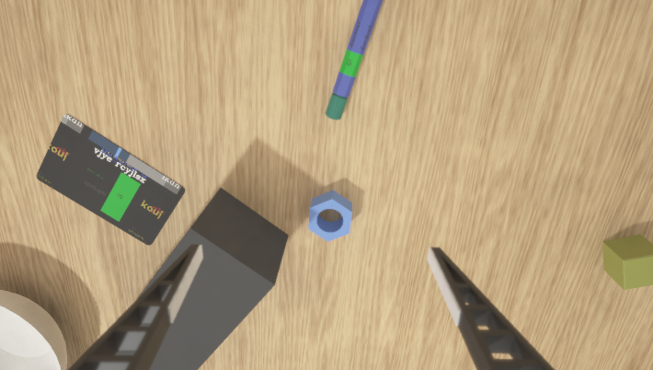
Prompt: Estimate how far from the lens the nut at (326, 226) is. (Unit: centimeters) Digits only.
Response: 25.9

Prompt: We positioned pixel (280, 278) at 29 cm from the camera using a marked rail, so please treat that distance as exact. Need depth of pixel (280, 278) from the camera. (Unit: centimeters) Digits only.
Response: 29

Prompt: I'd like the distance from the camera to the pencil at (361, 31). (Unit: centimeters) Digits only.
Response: 21.3

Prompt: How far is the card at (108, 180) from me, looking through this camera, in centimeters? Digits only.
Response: 26.6

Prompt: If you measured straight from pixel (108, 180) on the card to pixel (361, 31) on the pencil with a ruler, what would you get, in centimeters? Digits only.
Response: 18.8

